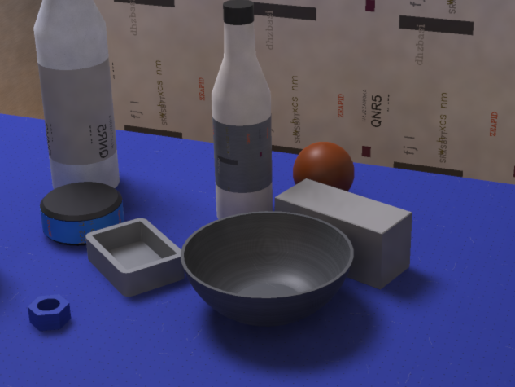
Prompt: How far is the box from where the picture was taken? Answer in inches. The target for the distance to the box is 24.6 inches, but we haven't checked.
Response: about 38.4 inches

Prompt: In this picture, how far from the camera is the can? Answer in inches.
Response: about 42.1 inches

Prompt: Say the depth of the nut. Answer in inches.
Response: about 36.9 inches

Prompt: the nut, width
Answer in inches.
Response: about 1.4 inches

